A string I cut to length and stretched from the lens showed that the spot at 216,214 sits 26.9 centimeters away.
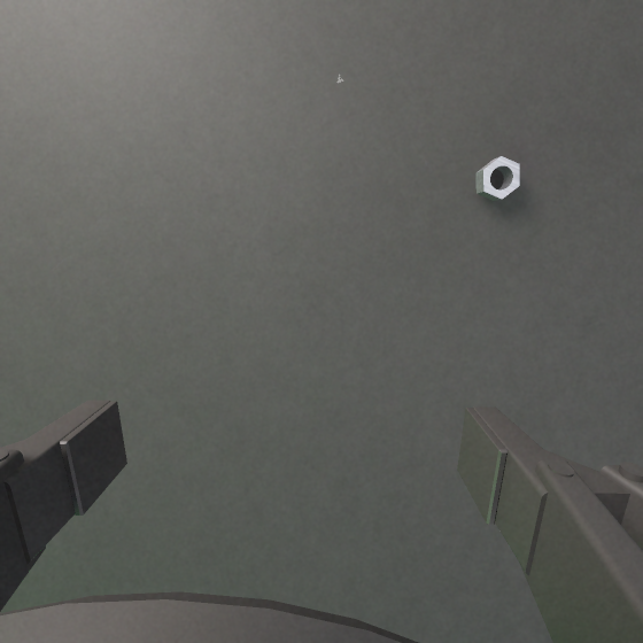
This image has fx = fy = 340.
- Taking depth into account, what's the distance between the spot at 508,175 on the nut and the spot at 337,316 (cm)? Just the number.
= 16.6
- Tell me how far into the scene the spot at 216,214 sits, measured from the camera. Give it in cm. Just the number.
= 26.9
